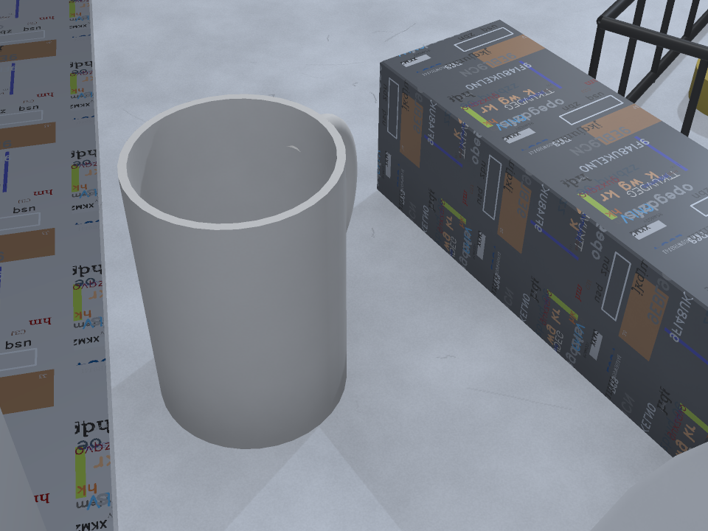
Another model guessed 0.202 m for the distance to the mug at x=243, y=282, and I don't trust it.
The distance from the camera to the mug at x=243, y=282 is 0.313 m.
